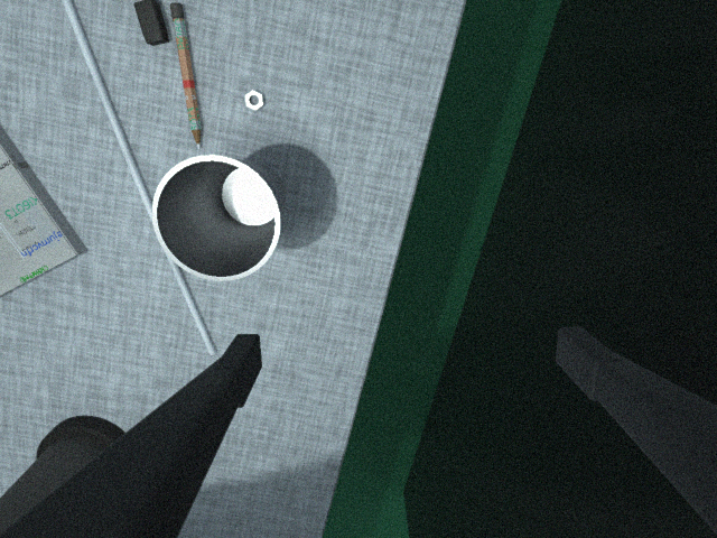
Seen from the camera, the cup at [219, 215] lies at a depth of 378 millimeters.
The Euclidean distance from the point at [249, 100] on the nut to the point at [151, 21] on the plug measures 86 millimeters.
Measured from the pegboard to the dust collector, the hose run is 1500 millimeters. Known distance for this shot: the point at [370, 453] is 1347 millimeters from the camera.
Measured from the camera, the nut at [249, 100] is 368 millimeters away.
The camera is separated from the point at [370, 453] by 1347 millimeters.
